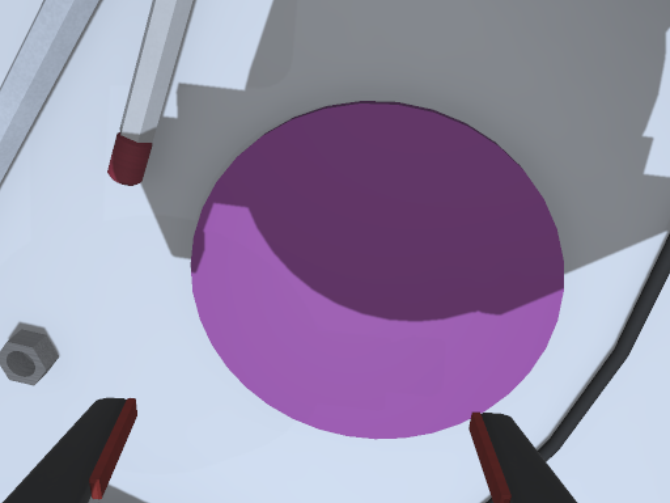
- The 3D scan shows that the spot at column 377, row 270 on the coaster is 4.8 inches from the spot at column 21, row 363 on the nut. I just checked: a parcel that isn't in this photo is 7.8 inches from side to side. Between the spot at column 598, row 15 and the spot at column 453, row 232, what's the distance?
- I get 2.3 inches.
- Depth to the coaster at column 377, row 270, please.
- The depth is 6.1 inches.
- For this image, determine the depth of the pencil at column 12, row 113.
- The depth is 5.6 inches.
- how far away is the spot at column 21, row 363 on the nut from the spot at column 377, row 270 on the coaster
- The answer is 4.8 inches.
